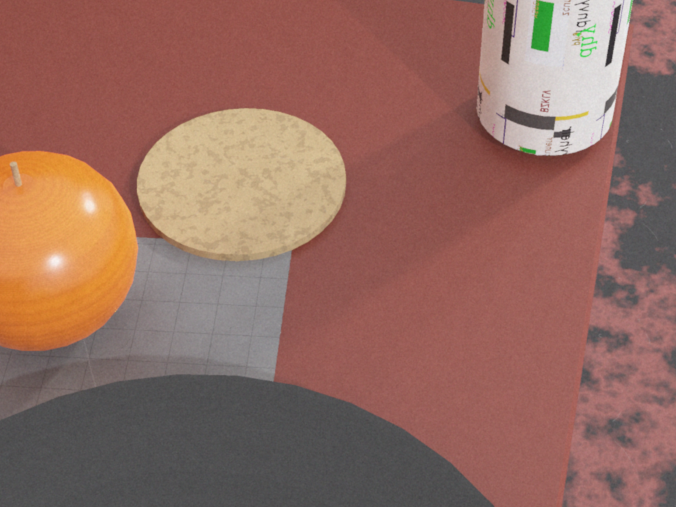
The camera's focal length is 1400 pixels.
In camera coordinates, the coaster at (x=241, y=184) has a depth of 607 millimeters.
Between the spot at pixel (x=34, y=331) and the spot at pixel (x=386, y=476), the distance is 140 millimeters.
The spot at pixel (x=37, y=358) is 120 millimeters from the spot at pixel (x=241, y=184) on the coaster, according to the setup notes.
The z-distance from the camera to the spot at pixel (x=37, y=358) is 554 millimeters.
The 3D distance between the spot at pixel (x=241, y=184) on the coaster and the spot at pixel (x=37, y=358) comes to 120 millimeters.
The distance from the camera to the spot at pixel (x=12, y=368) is 551 millimeters.
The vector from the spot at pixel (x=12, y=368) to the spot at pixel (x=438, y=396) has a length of 167 millimeters.
